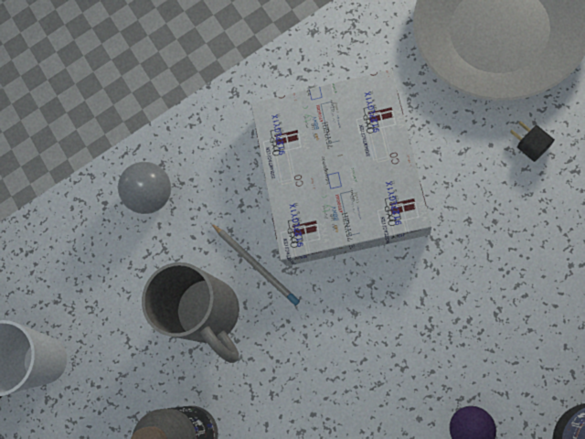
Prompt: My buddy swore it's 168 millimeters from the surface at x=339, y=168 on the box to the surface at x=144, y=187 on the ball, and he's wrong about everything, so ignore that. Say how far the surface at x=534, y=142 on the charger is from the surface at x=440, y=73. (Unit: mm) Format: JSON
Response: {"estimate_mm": 121}

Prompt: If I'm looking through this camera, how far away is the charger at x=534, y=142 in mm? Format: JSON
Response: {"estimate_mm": 687}

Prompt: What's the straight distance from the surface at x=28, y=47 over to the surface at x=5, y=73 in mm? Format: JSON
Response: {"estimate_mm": 89}

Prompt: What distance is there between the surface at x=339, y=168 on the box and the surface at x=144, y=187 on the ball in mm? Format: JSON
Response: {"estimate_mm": 203}

